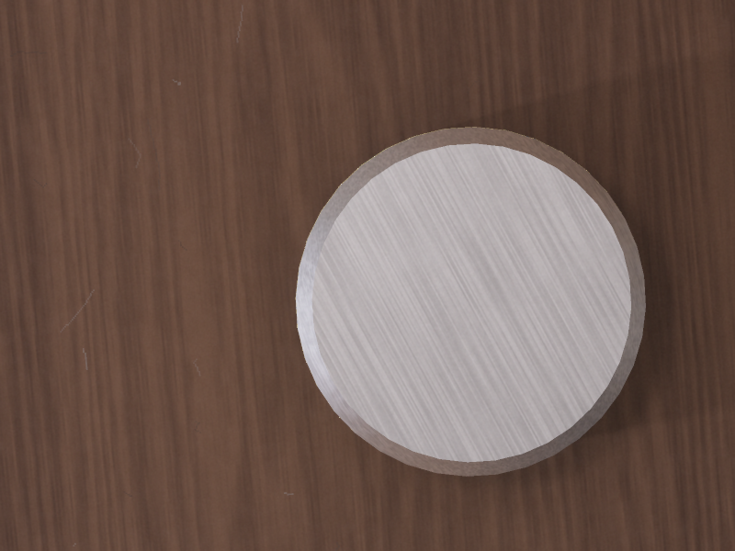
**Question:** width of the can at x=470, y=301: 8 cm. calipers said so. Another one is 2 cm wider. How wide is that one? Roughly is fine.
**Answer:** That would be 10 cm.

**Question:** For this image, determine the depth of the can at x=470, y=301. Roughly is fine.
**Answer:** It's 52 cm away.

